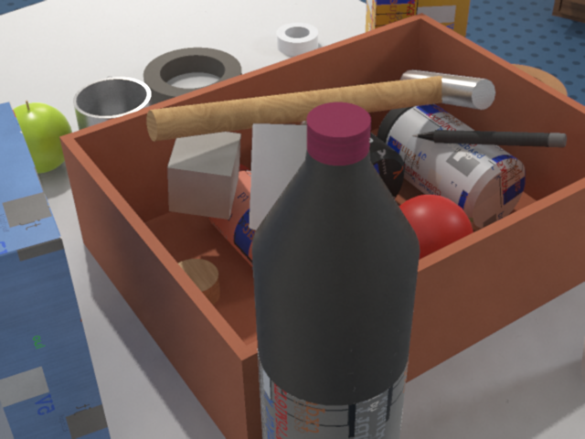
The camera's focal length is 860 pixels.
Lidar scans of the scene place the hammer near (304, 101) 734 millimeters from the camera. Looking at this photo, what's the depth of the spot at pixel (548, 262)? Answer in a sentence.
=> It's 705 millimeters away.
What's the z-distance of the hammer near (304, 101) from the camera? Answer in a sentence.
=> I'll go with the given 734 millimeters.
